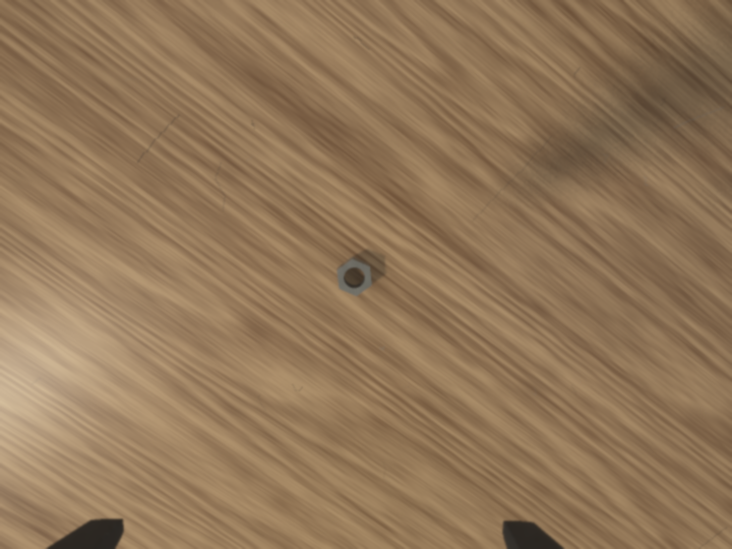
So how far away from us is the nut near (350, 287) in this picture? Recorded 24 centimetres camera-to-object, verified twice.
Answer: 24 centimetres
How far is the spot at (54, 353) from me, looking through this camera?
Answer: 25.2 centimetres
